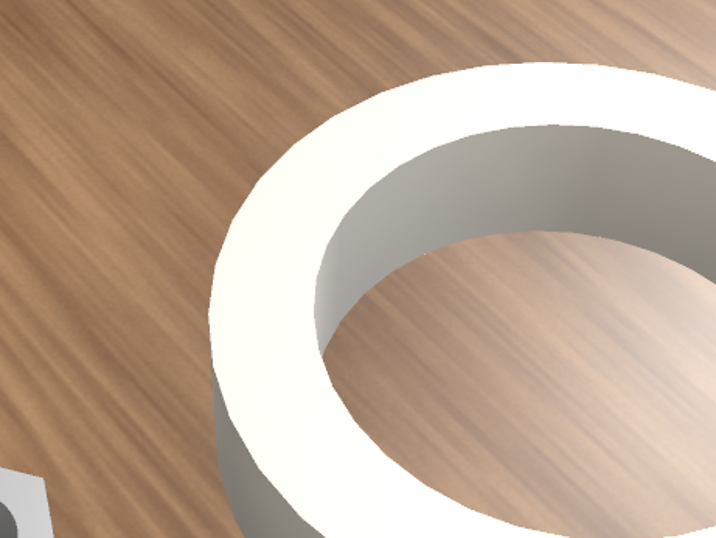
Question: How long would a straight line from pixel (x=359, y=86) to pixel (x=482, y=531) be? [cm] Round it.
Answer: 11 cm.

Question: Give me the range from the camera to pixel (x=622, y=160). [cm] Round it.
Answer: 26 cm.

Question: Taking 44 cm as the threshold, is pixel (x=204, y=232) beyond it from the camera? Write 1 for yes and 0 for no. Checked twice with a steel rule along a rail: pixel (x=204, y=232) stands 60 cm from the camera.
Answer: 1.

